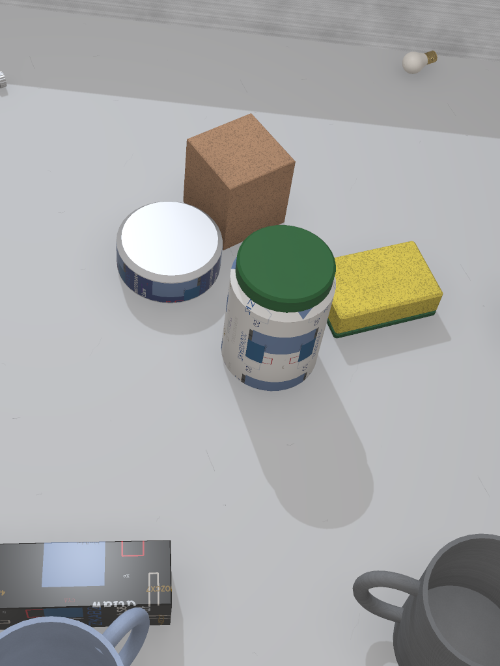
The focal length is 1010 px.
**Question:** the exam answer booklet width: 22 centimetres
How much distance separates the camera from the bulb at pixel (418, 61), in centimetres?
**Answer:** 98.1

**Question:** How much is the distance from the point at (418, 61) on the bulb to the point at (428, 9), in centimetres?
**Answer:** 36.8

